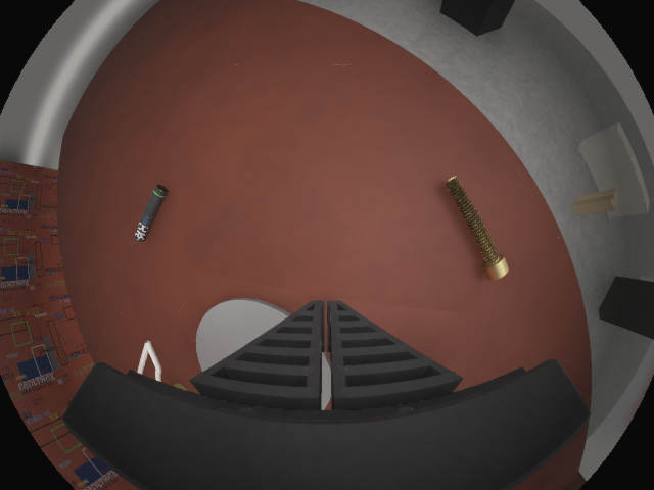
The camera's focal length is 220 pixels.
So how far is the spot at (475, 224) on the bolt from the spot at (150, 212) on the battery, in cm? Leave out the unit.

19.2

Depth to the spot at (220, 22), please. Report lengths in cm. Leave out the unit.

11.9

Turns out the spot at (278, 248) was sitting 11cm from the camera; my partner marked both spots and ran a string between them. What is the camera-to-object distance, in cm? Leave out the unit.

11

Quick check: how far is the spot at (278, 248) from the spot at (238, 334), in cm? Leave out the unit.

5.6

